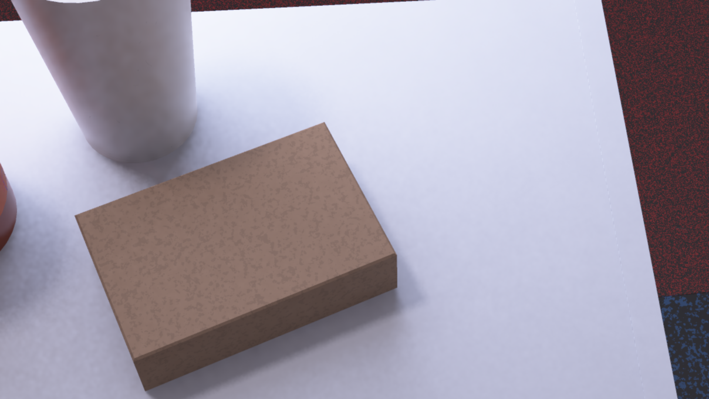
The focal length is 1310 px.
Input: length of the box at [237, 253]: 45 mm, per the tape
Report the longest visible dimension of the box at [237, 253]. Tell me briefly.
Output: The overall length of the box at [237, 253] works out to 45 mm.
